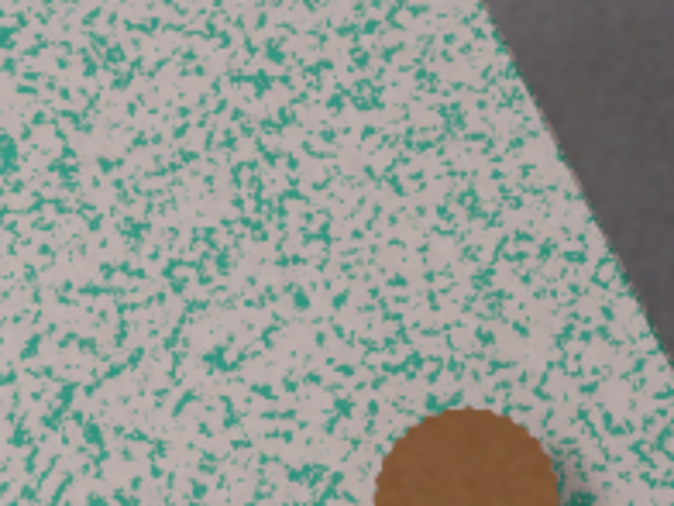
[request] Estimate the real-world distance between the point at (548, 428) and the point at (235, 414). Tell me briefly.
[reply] About 3.4 inches.
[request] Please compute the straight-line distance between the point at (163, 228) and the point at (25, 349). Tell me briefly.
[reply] Just about 2 inches.
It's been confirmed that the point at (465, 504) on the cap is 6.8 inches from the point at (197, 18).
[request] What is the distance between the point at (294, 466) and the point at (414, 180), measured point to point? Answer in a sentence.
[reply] It comes to 3.5 inches.
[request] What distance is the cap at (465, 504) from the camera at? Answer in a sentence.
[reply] The depth is 16.5 inches.
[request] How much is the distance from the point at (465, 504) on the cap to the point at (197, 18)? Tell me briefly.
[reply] 6.8 inches, going by the figure you gave.
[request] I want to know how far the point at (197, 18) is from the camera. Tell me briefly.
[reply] 19.5 inches from the camera.
